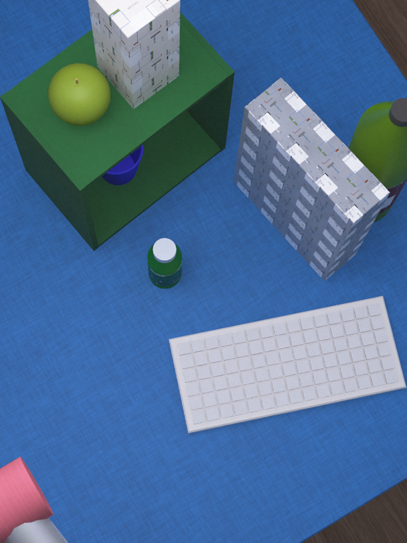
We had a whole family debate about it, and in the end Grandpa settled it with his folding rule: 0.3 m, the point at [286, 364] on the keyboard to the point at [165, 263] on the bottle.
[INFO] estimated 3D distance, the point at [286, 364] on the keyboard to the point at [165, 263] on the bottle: 0.3 m
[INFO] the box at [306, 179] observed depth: 2 m
